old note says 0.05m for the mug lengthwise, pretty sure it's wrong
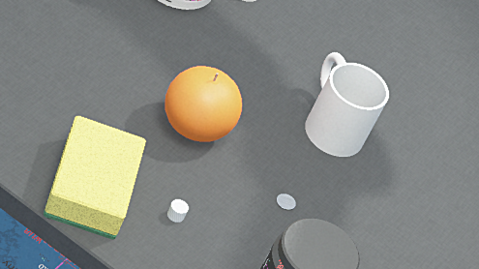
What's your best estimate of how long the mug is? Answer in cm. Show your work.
Depth ≈ 211.6 cm
Opposite edges: (321, 149), (363, 65)
Size in the image = √((363 - 321)² + (149 - 65)²) = 94 px
Focal length ≈ 1970 px
Actual size = depth · size in the image / focal length = 211.6 · 94 / 1970 = 10.1 cm
